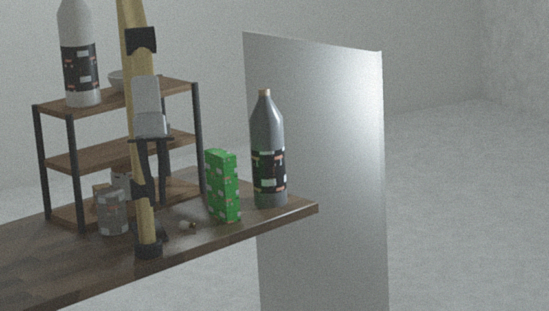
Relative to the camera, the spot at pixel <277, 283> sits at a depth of 11.9 feet.
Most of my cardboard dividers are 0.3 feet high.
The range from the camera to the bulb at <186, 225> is 9.5 feet.
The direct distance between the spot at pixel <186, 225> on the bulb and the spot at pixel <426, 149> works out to 11.1 feet.
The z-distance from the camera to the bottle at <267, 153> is 9.8 feet.
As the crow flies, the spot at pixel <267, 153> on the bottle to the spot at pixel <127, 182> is 1.3 feet.
